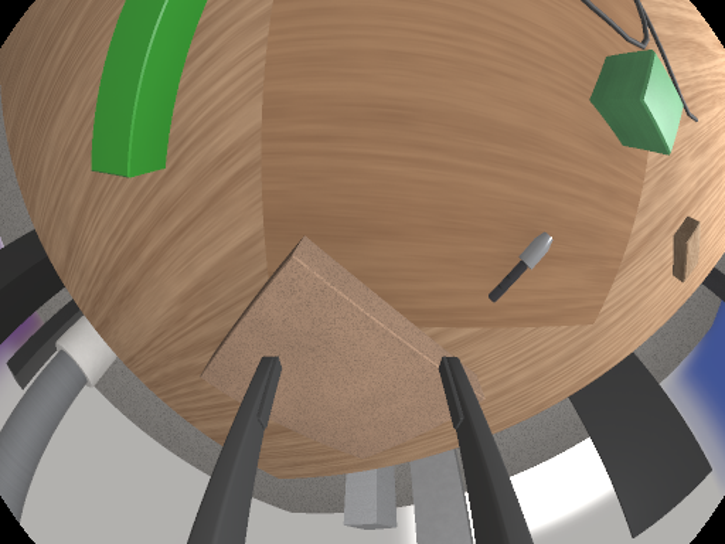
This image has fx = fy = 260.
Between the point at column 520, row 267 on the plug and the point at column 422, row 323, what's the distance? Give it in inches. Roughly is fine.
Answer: 3
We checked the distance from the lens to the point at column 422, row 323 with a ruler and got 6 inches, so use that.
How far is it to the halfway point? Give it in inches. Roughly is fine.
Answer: 3
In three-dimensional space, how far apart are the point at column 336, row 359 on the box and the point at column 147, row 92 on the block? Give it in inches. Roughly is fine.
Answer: 6
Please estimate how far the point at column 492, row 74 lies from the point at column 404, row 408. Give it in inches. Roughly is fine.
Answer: 8
